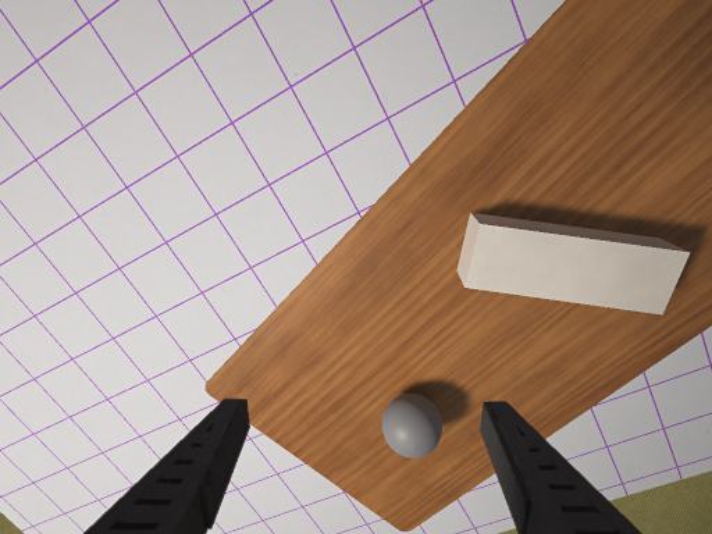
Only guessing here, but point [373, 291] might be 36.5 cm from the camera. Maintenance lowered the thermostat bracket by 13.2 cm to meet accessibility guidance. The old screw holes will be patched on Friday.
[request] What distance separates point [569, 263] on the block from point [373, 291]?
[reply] Around 16 cm, point to point.
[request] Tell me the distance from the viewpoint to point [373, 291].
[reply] 37.2 cm.
